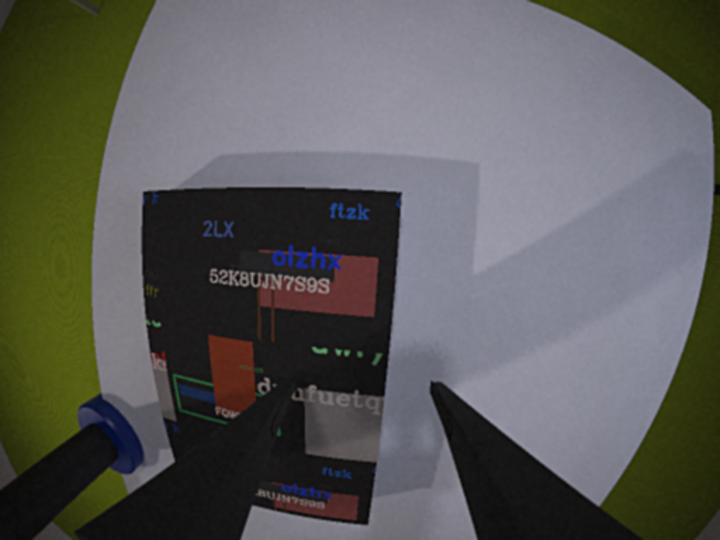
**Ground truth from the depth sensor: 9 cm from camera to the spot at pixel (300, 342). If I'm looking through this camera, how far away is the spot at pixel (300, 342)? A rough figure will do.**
It's 9 cm.

